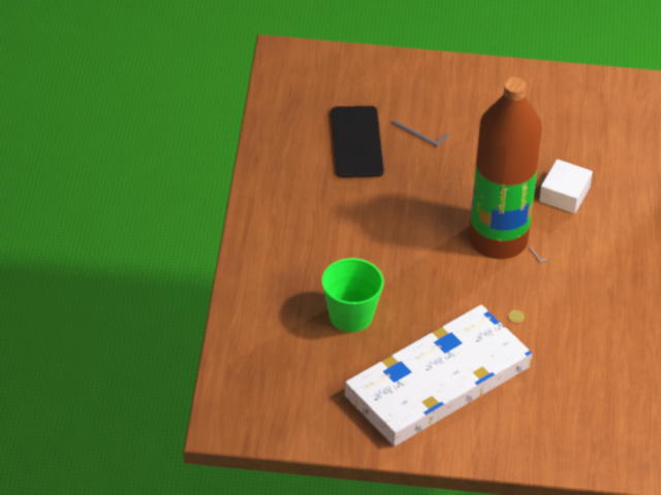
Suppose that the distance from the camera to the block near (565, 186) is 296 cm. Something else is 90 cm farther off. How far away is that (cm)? 386 cm
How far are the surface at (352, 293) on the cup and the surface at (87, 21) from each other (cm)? 143 cm
